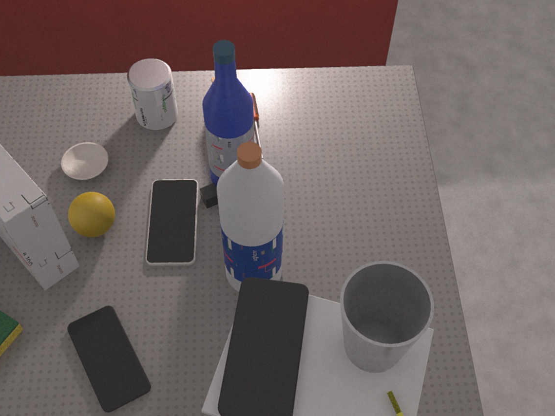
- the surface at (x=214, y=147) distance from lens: 112.3 cm.
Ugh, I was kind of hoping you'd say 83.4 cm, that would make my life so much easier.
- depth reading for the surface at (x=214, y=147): 112.3 cm.
